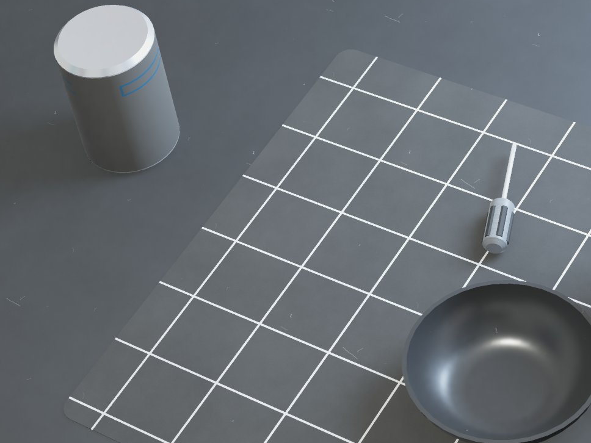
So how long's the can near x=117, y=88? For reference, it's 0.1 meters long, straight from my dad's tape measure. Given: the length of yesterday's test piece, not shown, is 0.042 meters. 0.1 meters
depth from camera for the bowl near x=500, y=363 approx. 1.01 meters
